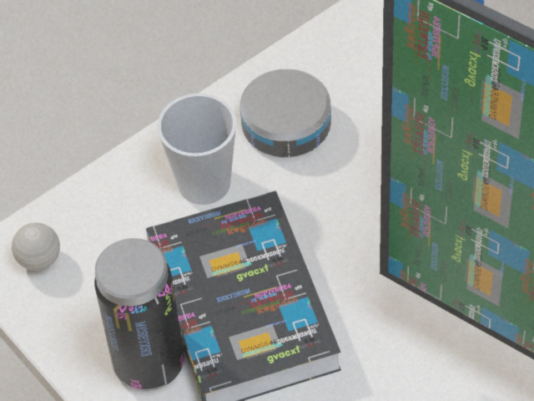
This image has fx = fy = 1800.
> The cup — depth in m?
That's 1.6 meters.
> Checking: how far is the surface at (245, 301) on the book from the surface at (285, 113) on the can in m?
0.2 meters
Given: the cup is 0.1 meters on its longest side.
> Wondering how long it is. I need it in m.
0.1 meters.
